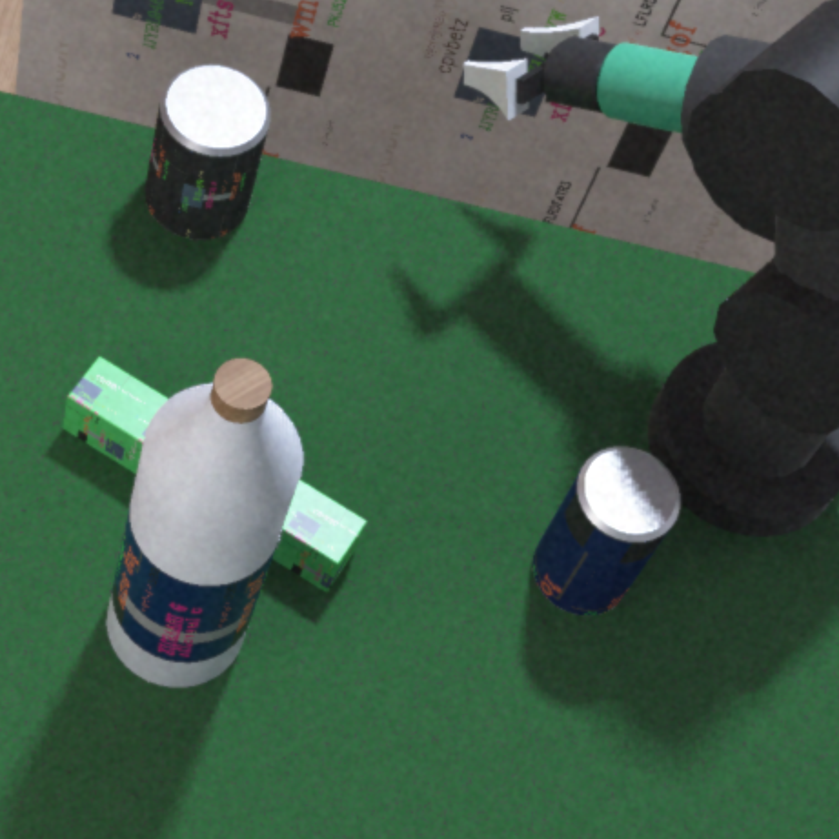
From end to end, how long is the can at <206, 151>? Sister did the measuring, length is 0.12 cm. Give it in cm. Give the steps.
0.12 cm can't be right, so I'll go by the picture.
Distance from the camera ≈ 153.8 cm
Edges: (184, 235), (226, 67)
Size in the image = √((226 − 184)² + (235 − 67)²) = 173 px
Focal length ≈ 2270 px
Physical size = distance from the camera × size in the image ÷ focal length = 153.8 × 173 ÷ 2270 = 11.7 cm
